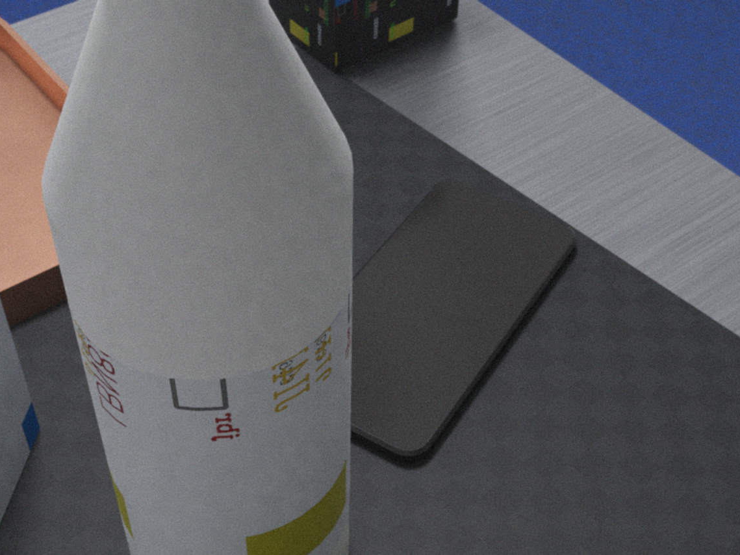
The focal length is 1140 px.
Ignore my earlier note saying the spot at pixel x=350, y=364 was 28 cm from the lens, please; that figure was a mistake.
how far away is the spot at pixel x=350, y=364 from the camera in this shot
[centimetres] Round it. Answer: 33 cm
